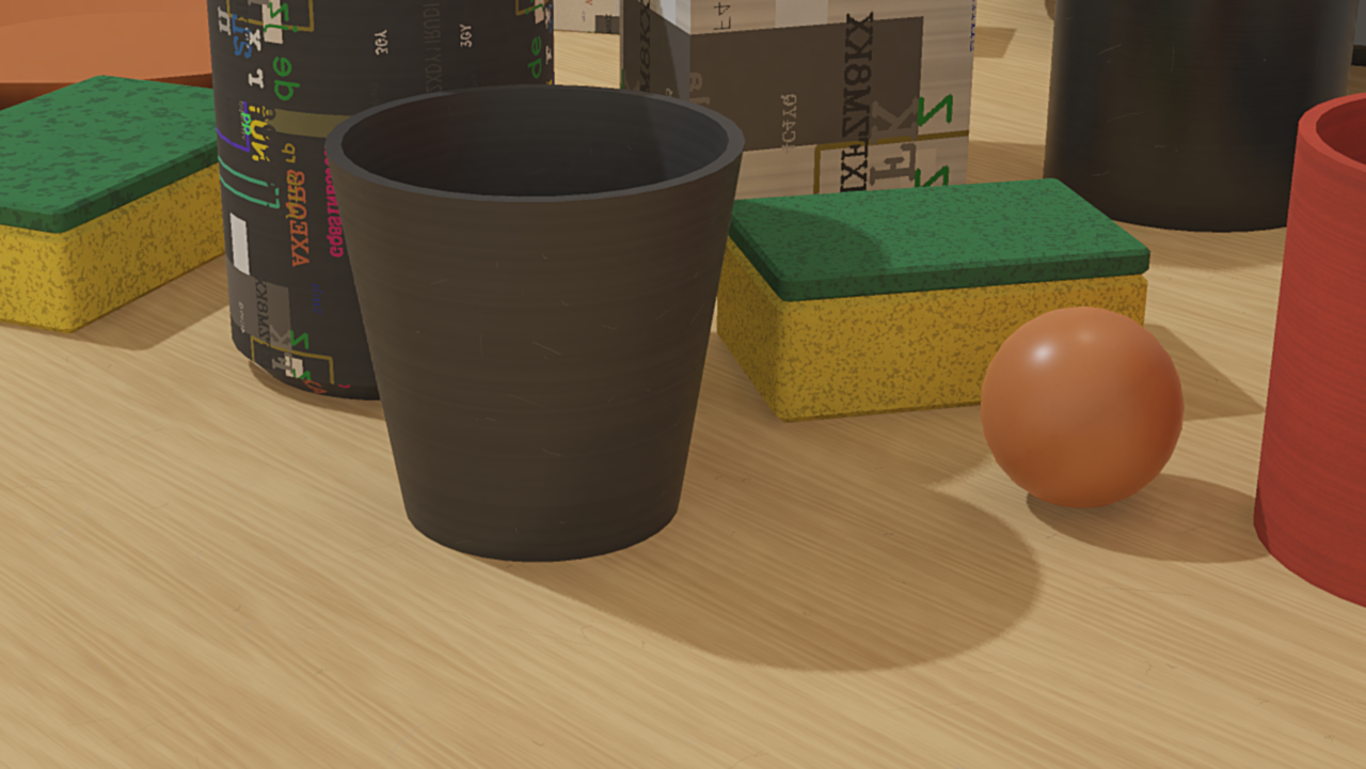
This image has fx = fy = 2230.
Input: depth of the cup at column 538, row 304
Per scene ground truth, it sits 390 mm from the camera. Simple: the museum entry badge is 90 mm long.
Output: 390 mm
